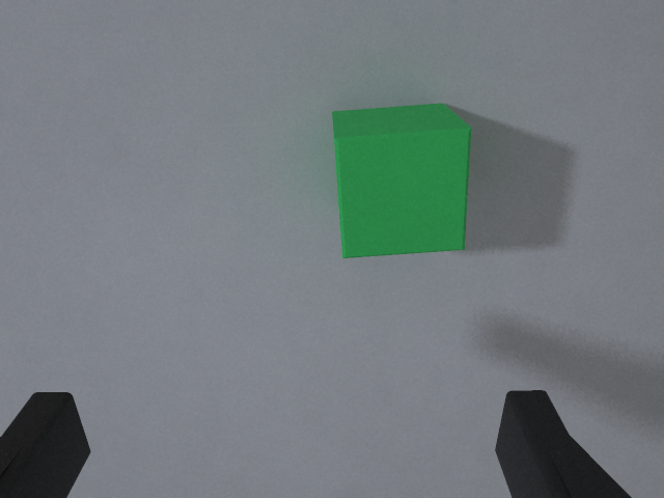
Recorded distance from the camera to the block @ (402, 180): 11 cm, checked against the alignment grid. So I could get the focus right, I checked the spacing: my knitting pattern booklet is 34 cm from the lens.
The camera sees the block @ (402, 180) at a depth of 11 cm.
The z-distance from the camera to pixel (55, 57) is 12 cm.
